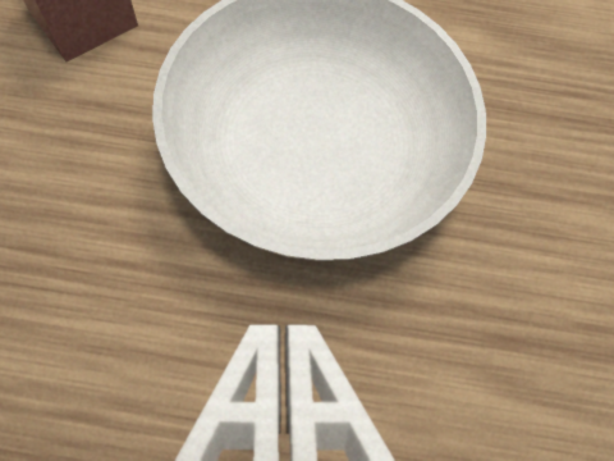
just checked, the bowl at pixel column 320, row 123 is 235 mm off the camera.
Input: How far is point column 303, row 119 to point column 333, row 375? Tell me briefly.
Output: It comes to 154 mm.
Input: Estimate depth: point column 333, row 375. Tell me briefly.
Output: Depth: 101 mm.
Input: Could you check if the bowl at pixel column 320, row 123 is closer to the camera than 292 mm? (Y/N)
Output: Y.
